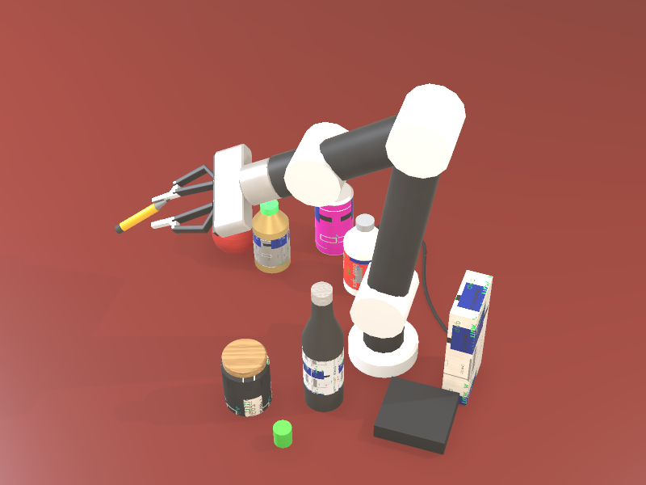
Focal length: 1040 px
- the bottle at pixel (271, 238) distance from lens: 5.6 ft.
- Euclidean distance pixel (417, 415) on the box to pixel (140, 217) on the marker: 1.7 ft.
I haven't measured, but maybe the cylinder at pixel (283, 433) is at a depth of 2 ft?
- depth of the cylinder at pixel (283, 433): 4.9 ft.
